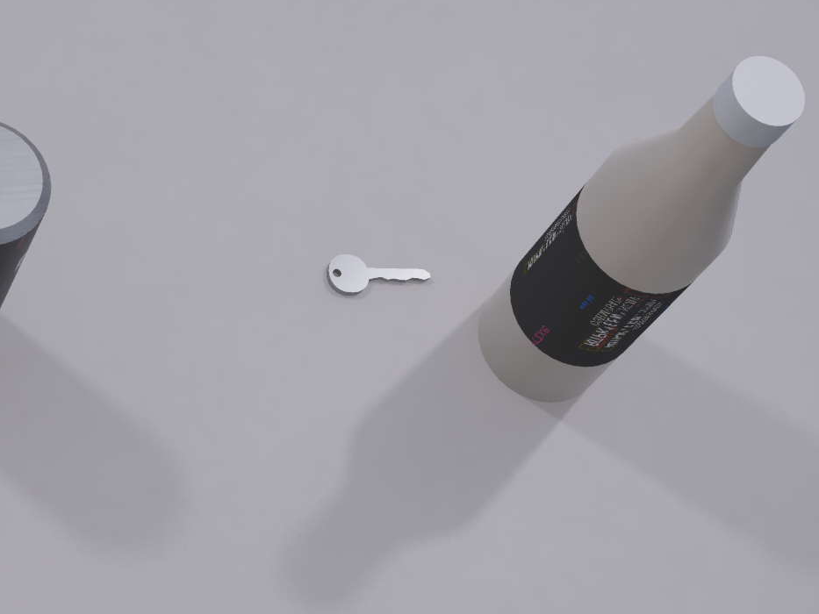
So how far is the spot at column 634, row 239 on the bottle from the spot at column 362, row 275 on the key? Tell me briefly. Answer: Around 16 cm.
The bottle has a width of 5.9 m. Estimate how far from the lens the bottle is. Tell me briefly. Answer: Approximately 103.3 cm.
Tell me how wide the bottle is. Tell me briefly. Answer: I think there's been a mix-up: it looks like 5.9 cm, not 5.9 m.
